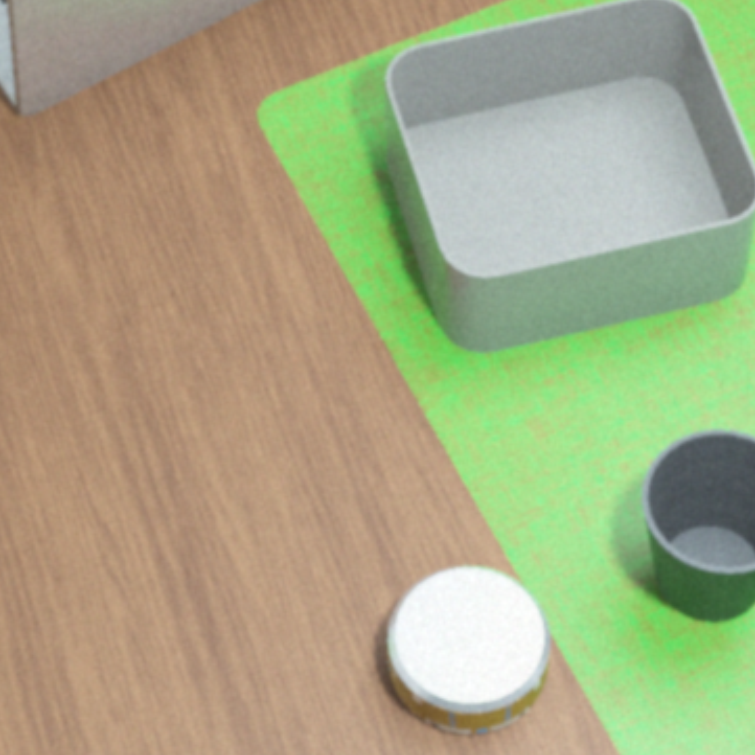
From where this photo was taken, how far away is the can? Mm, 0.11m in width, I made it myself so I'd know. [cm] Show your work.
Real size ≈ 11.0 cm (given)
Edge pixels: (390, 650), (548, 650)
Apparent size = 548 - 390 = 158 px
Focal length ≈ 3070 px
Distance from the camera = focal length · real size / apparent size = 3070 · 11.0 / 158 = 213.7 cm
